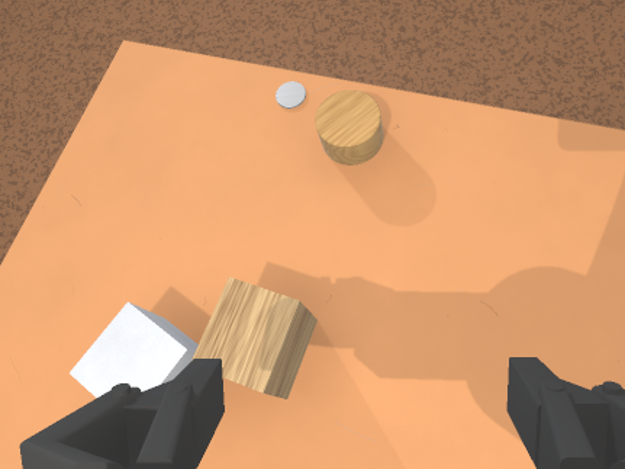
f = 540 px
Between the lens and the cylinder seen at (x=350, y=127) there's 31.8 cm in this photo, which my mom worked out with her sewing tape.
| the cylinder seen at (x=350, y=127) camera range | 31.8 cm. |
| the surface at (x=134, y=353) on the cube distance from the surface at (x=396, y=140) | 19.5 cm. |
